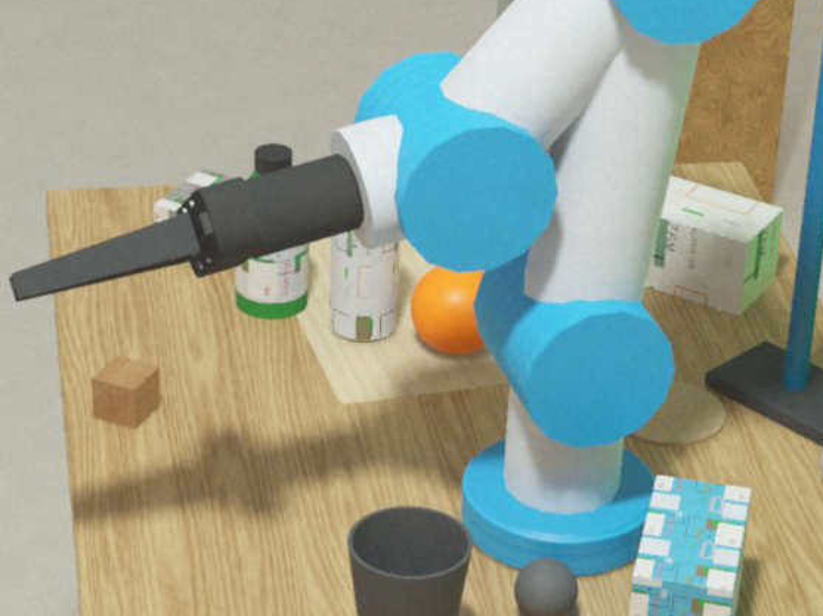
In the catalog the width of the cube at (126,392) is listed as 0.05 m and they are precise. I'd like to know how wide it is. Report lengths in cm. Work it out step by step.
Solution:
Physical span ~ 5.0 cm (your figure)
So the width is 5.0 cm.
